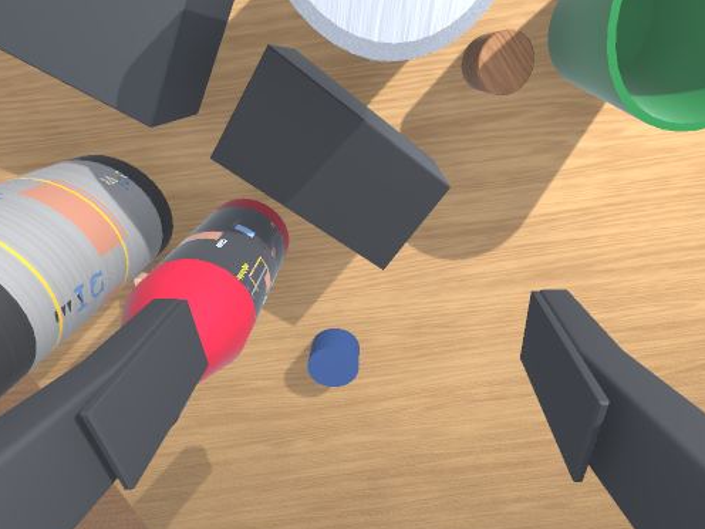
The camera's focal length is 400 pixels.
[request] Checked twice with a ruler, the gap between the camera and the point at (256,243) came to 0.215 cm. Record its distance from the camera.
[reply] I think there's been a mix-up: it looks like 0.215 meters, not 0.215 cm.
